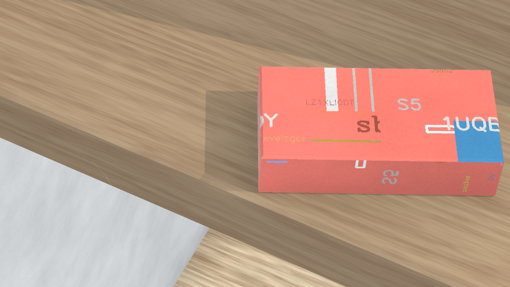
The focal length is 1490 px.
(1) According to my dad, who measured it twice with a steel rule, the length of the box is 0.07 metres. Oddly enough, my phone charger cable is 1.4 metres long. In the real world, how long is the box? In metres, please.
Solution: The span of the box along its longest direction is 0.07 metres.
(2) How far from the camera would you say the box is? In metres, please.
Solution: Along the camera's viewing axis, the box is 0.43 metres out.
